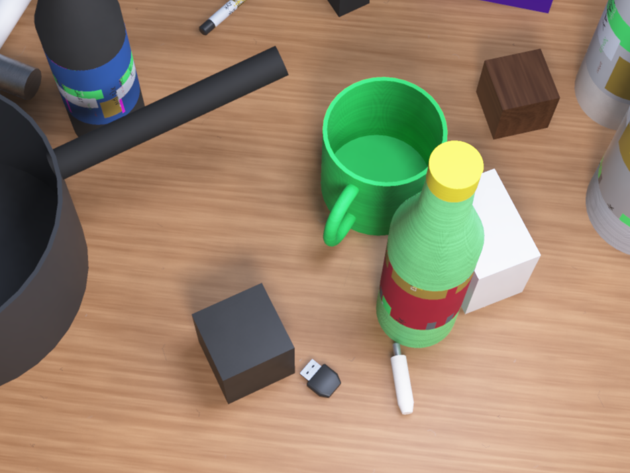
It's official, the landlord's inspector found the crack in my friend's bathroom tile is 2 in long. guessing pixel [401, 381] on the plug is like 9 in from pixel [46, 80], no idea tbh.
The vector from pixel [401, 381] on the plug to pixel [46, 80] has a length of 15 in.
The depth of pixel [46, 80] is 35 in.
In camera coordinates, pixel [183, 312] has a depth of 32 in.
